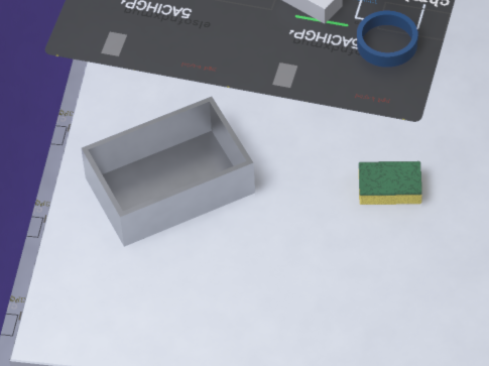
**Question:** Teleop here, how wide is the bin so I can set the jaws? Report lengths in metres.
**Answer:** 0.15 m.

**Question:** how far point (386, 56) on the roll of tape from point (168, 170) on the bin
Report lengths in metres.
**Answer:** 0.37 m.

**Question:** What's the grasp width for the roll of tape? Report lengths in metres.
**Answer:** 0.09 m.

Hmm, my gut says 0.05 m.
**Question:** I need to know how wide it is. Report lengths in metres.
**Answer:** 0.09 m.

